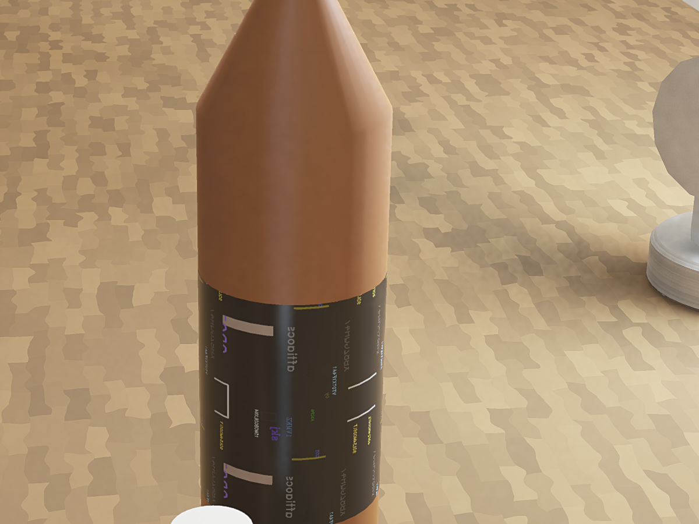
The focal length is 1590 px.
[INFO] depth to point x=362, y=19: 1841 mm.
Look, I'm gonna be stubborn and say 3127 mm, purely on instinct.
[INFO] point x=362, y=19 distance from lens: 1841 mm.
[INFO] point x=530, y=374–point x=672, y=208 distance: 340 mm.
